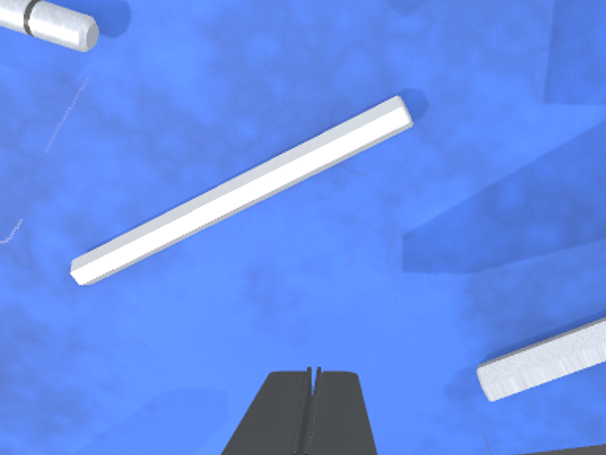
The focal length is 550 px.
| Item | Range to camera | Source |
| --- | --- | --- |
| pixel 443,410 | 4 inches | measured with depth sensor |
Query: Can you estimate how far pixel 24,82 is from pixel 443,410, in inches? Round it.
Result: 3
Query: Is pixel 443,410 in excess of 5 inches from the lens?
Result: no
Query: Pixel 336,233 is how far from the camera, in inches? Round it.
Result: 4
